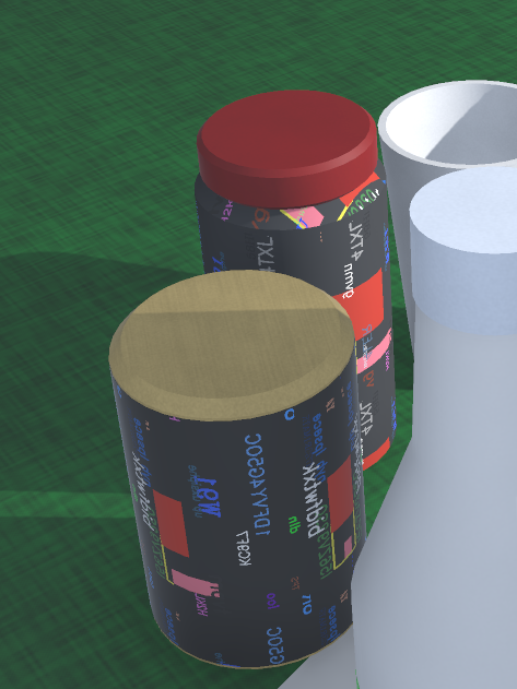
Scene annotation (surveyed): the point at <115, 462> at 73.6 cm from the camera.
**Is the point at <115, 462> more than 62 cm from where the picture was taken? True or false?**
True

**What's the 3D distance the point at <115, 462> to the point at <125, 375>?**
18.3 cm

